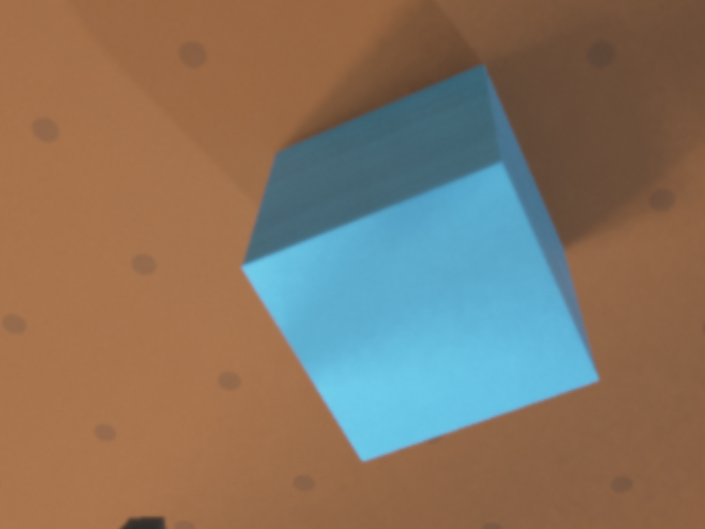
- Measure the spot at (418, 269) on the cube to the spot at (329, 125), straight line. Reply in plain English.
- I get 4.6 centimetres.
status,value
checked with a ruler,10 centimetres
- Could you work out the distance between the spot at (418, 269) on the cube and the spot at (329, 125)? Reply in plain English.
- It's 10 centimetres.
